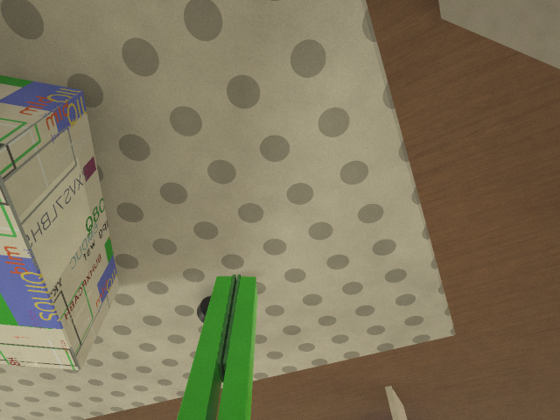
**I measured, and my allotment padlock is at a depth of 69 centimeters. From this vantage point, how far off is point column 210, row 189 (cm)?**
18.1

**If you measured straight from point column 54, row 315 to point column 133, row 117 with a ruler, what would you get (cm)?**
10.1

